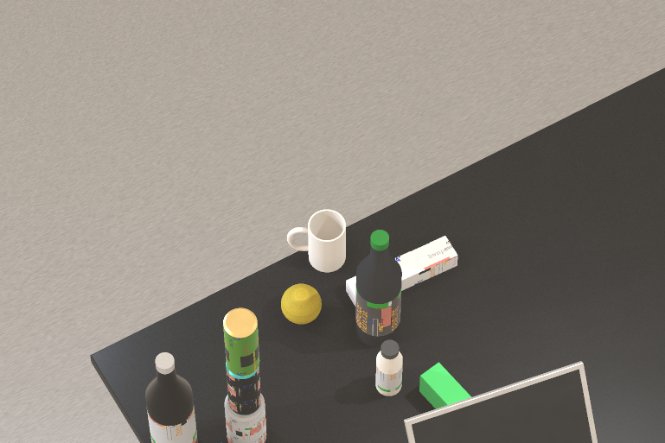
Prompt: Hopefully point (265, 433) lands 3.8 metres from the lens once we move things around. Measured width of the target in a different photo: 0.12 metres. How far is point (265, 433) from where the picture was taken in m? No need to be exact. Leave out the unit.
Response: 4.3

